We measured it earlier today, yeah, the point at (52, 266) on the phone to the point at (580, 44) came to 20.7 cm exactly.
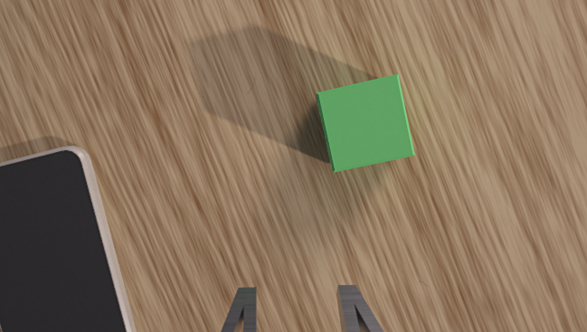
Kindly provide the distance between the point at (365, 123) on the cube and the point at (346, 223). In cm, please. 4.5cm
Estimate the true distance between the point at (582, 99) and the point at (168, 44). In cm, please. 14.7cm
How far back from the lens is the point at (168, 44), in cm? It's 16.2cm away.
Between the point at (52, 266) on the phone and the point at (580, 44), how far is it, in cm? Using the given value, 20.7cm.
